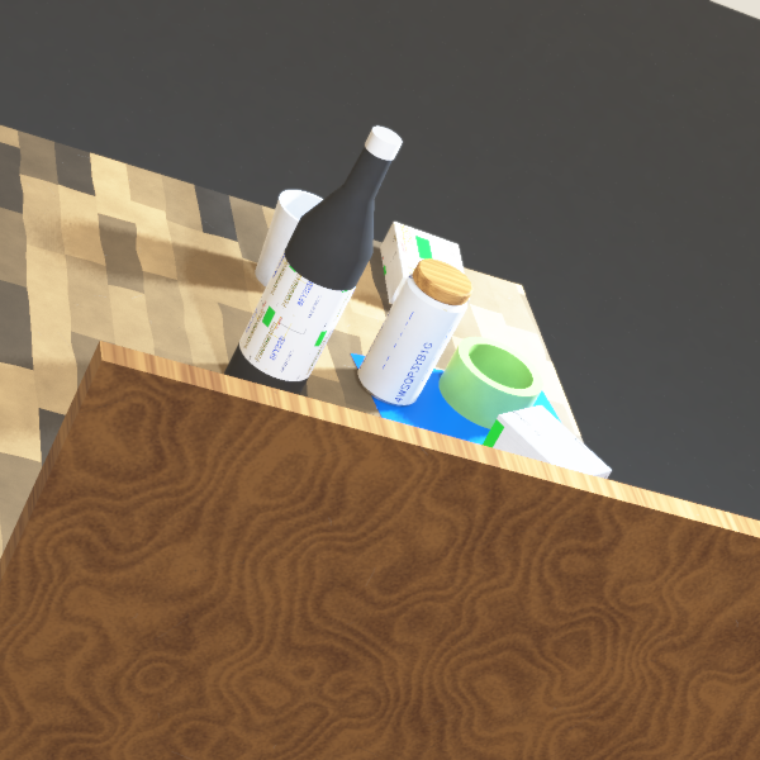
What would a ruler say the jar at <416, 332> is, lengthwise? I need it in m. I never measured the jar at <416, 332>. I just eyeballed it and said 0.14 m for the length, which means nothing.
0.15
